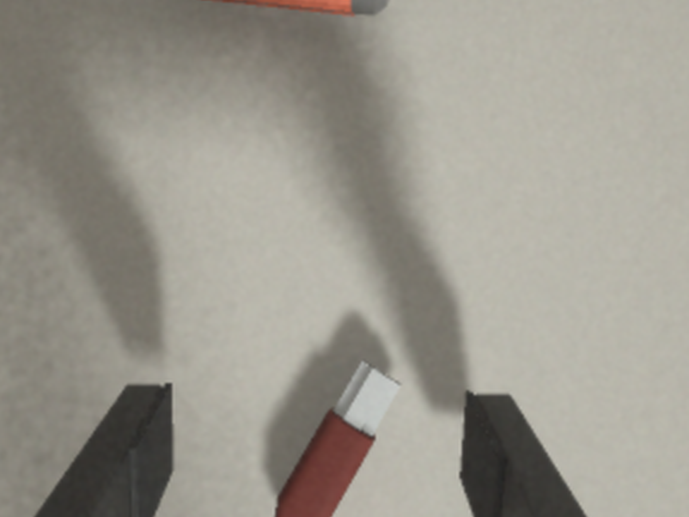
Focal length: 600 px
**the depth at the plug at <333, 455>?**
roughly 15.5 cm

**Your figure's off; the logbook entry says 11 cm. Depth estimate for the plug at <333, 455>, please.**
11 cm

